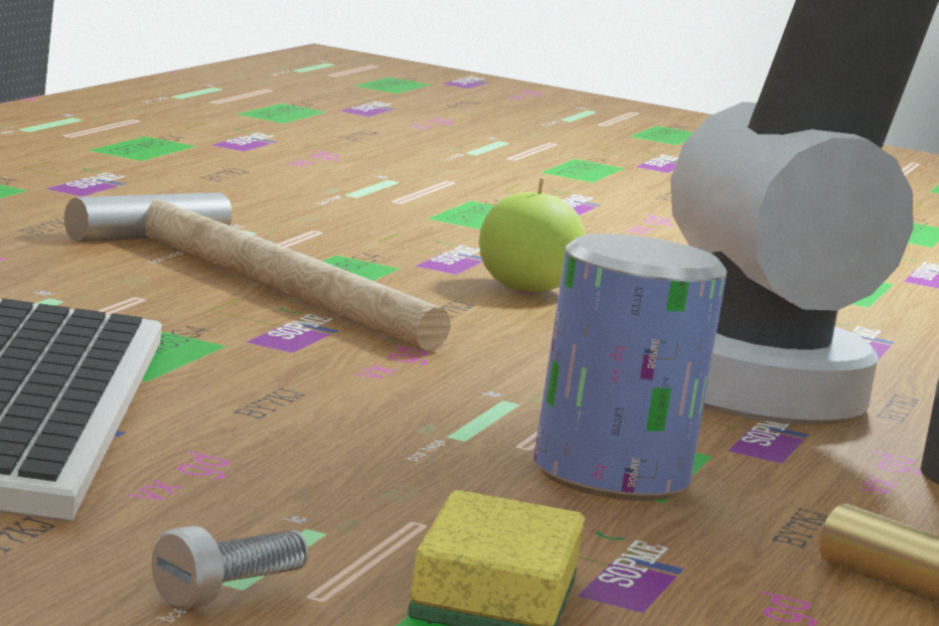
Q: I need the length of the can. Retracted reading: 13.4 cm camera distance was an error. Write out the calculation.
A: Depth ~ 114.7 cm
Endpoints: (606, 497), (649, 237)
Span in pixels = sqrt((649 - 606)**2 + (497 - 237)**2) = 264 px
Focal length ~ 2500 px
Physical span = depth * span in pixels / focal length = 114.7 * 264 / 2500 = 12.1 cm
